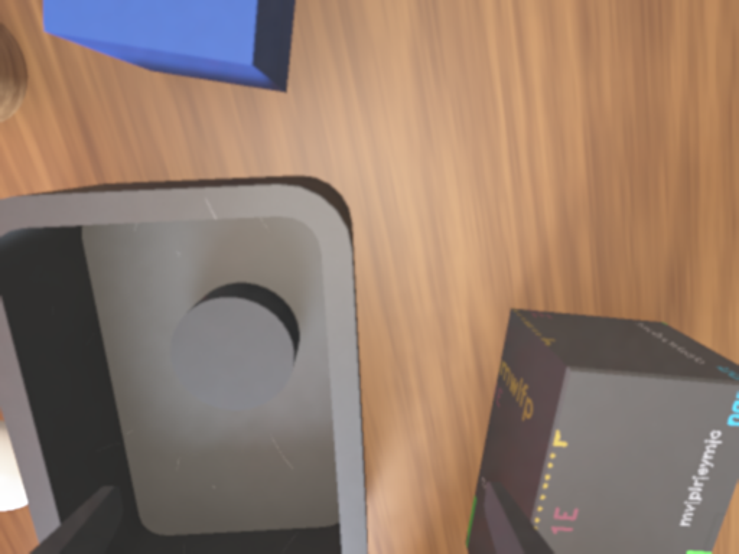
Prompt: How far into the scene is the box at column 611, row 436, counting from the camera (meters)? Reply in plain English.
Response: Roughly 0.124 metres from the viewpoint.

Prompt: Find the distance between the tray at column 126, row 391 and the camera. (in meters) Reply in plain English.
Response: Maybe 0.164 metres.

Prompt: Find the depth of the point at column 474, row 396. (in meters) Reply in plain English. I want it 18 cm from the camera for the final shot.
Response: The camera is 0.172 metres from the point at column 474, row 396.

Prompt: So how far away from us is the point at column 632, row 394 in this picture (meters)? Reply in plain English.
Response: It's 0.12 metres away.

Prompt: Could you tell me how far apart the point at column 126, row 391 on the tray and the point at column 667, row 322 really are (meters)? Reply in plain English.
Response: Just about 0.191 metres.

